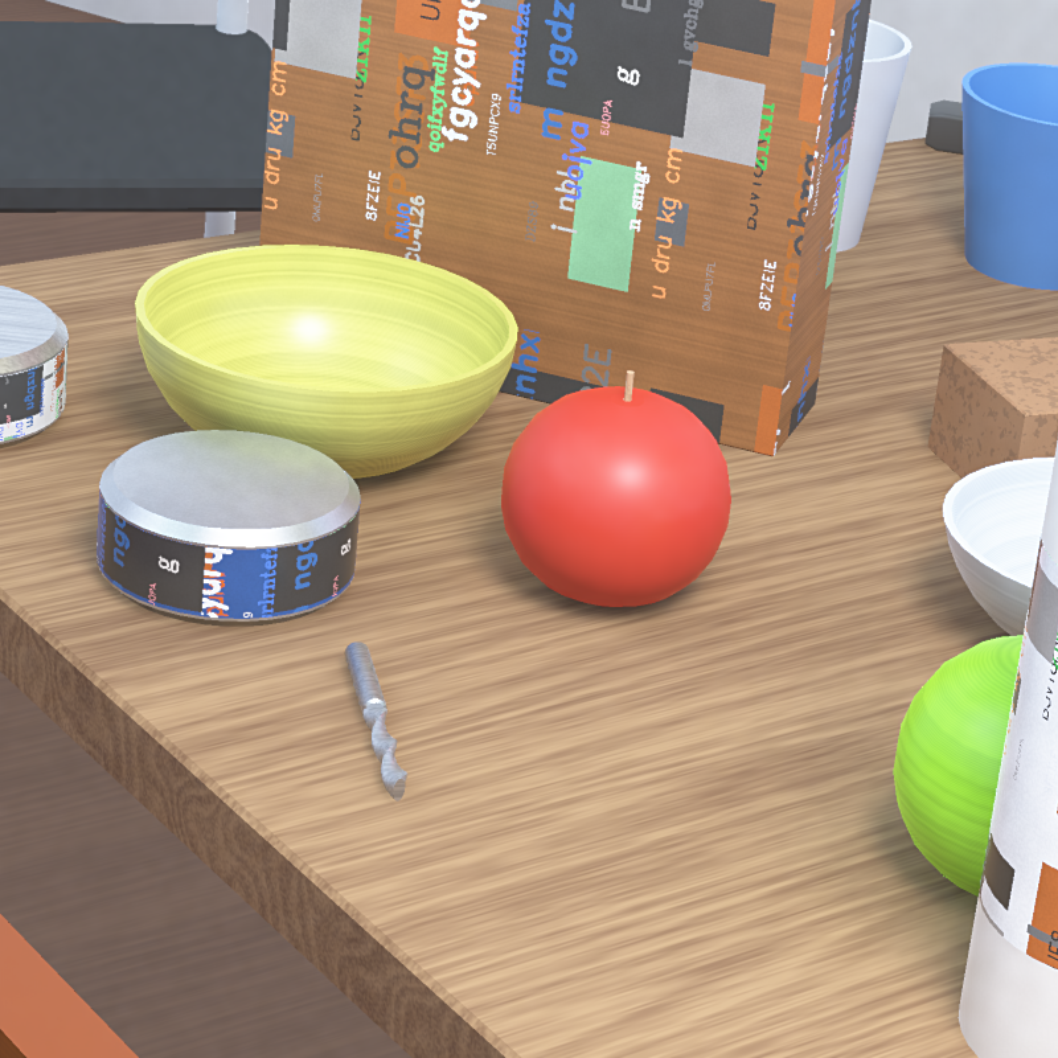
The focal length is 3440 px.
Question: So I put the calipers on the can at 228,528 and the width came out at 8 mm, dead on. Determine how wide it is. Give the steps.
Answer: 8 mm can't be right, so I'll go by the picture.
Distance from the camera ~ 112.2 cm
Edge pixels: (98, 518), (357, 538)
Span in pixels = sqrt((357 - 98)**2 + (538 - 518)**2) = 260 px
Physical span = distance from the camera * span in pixels / focal length = 112.2 * 260 / 3440 = 8.5 cm
